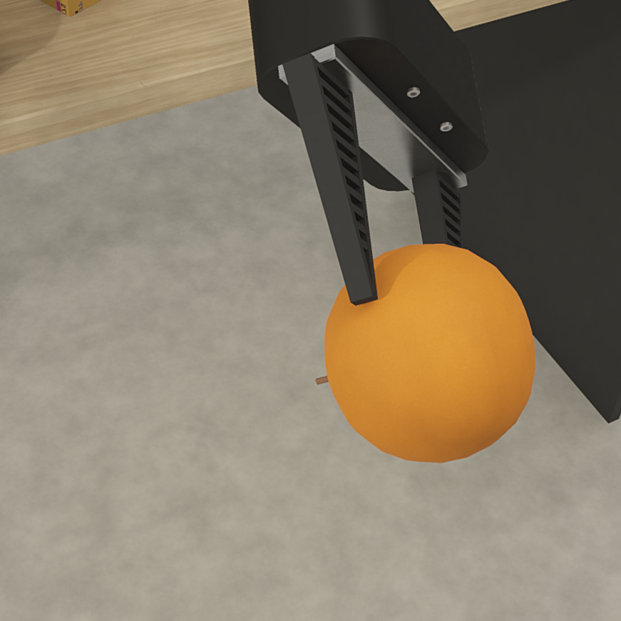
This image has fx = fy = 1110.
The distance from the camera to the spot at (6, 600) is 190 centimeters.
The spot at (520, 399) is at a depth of 51.7 centimeters.
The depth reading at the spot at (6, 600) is 190 centimeters.
